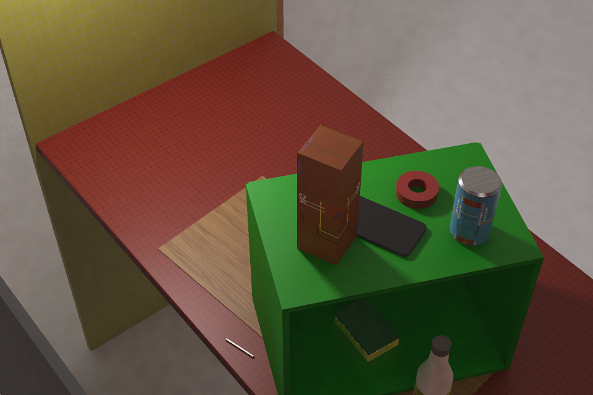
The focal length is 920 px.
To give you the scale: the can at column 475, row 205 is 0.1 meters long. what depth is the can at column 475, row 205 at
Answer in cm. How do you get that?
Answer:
True size ≈ 10.0 cm (given)
Endpoints: (465, 244), (483, 167)
Apparent size = sqrt((483 - 465)^2 + (244 - 167)^2) = 79 px
Distance from the camera = focal length * true size / apparent size = 920 * 10.0 / 79 = 116.5 cm
